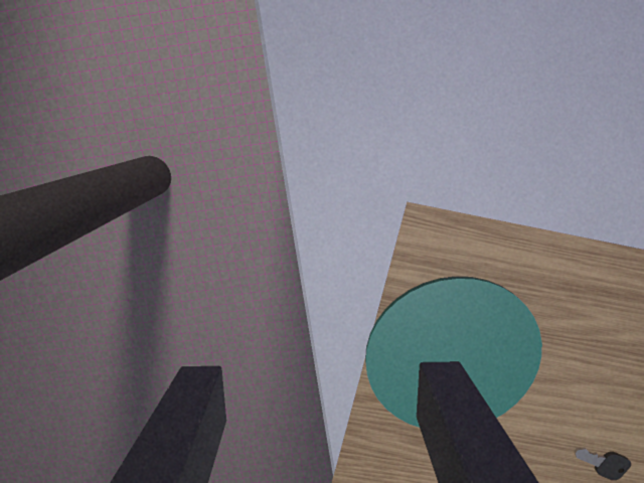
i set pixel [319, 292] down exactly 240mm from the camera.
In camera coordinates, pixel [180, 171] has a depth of 933mm.
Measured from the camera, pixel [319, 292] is 240mm away.
